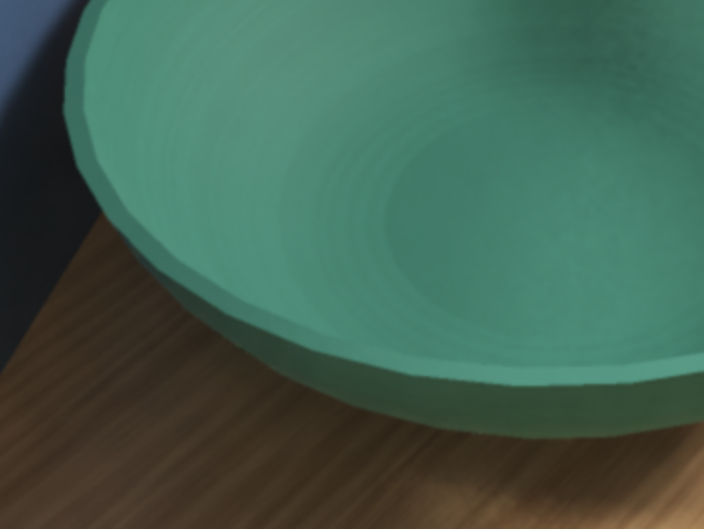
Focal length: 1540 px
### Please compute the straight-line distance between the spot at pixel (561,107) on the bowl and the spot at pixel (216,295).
11.2 centimetres

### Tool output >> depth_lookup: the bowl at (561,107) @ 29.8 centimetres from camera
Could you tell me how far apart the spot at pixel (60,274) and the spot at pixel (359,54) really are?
7.2 centimetres

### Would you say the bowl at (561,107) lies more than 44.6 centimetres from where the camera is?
no

